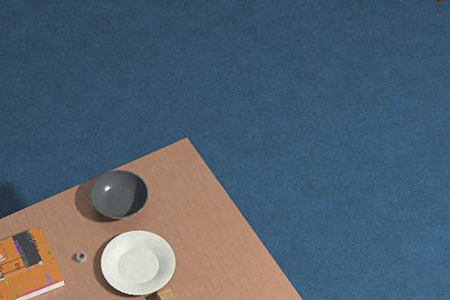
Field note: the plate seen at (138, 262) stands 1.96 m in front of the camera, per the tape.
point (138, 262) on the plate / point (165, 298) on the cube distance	0.12 m.
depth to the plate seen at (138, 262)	1.96 m.
